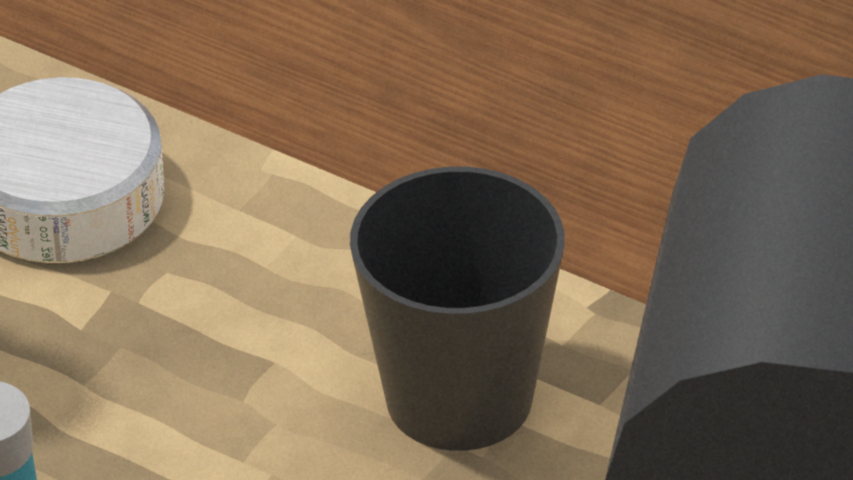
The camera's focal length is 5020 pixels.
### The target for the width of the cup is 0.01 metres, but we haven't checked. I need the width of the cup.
0.08 metres.

